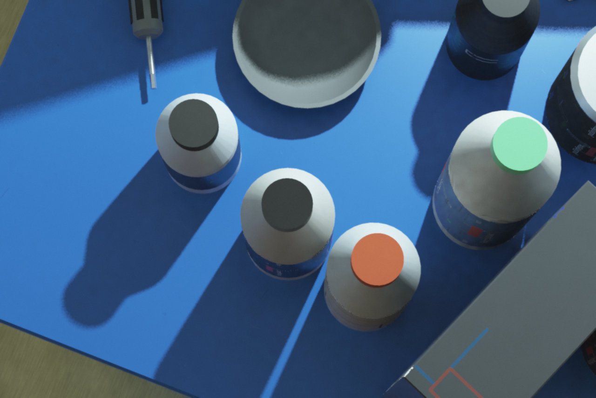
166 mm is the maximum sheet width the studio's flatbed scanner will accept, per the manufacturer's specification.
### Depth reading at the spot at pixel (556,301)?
Estimated at 885 mm.

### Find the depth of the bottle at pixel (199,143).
I'd estimate 1010 mm.

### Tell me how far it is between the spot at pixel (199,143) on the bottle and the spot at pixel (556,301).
~250 mm

